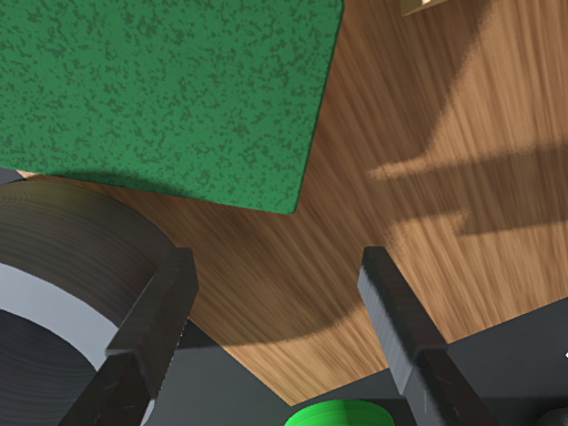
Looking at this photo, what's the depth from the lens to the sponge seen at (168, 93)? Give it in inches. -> 2.8 inches
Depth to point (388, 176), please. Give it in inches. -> 4.4 inches
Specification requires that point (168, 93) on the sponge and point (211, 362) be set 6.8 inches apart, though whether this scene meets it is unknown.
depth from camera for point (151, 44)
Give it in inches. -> 2.6 inches
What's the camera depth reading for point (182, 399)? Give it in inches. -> 7 inches
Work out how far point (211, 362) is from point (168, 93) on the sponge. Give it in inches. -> 6.2 inches
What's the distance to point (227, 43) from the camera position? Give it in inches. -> 2.6 inches
